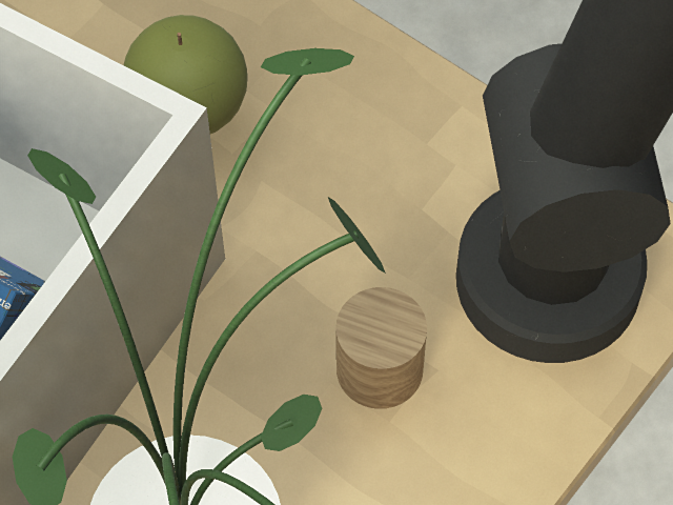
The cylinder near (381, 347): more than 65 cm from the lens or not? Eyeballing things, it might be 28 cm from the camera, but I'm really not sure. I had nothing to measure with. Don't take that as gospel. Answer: yes
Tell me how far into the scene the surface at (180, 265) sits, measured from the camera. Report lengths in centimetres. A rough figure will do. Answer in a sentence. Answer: It's roughly 103 cm from the lens.
